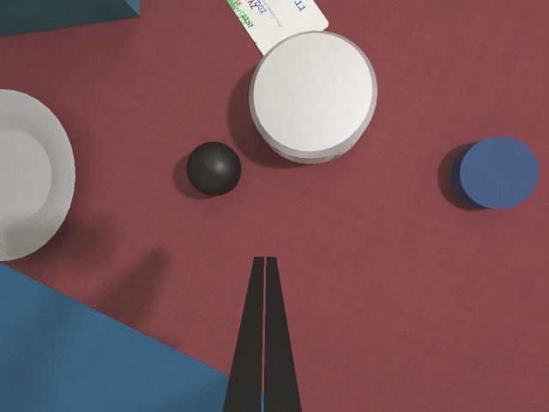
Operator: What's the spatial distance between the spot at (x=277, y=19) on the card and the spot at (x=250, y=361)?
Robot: 24.2 cm
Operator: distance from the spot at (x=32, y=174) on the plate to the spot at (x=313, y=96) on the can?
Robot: 24.9 cm
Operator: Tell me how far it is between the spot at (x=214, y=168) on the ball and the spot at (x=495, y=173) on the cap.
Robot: 18.9 cm
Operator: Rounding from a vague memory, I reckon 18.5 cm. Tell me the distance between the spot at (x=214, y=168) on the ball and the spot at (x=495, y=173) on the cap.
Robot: 18.9 cm
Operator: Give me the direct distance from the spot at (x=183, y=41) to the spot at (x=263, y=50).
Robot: 6.8 cm
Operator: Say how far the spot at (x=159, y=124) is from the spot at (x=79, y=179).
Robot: 8.7 cm
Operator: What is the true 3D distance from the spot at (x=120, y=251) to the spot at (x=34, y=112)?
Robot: 13.6 cm
